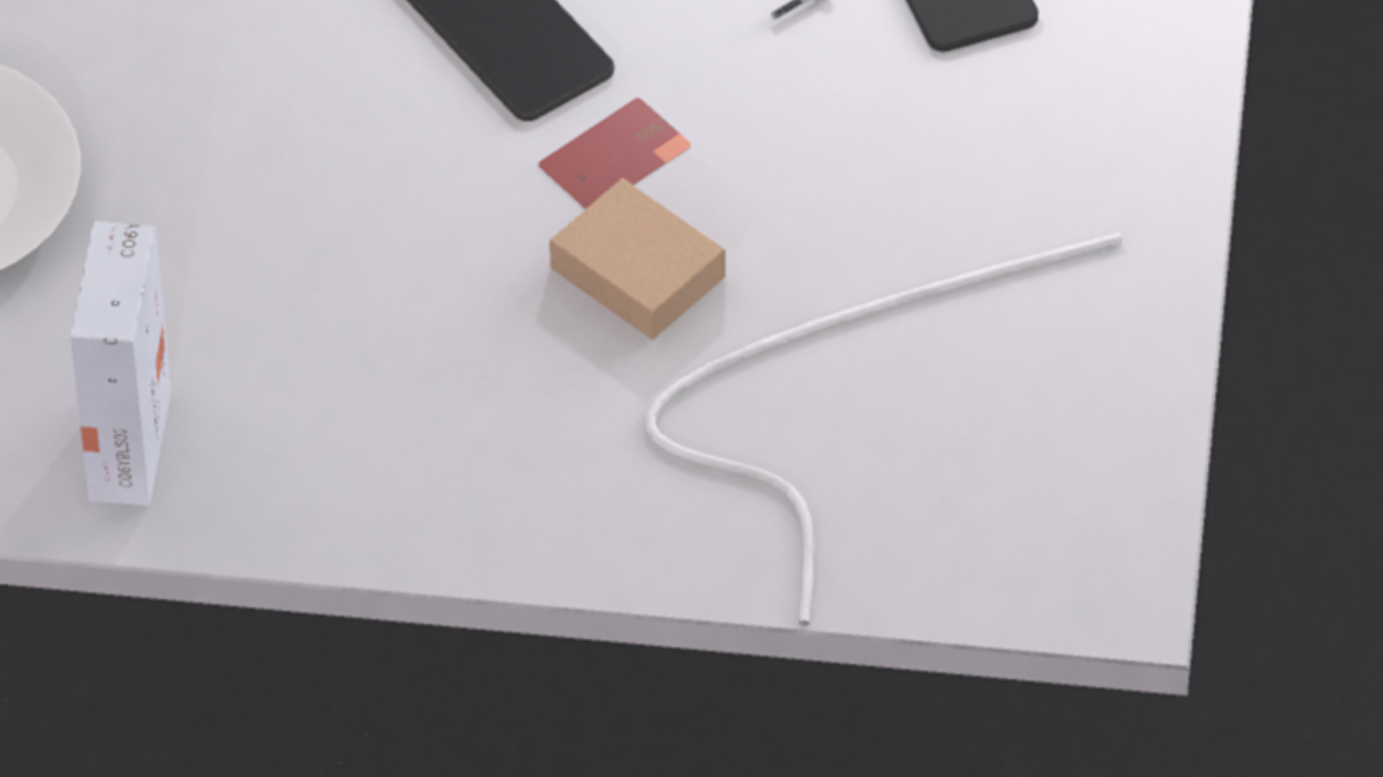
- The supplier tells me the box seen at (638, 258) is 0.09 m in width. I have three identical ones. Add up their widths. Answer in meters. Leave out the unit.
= 0.27
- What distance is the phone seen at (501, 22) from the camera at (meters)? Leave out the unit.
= 4.48
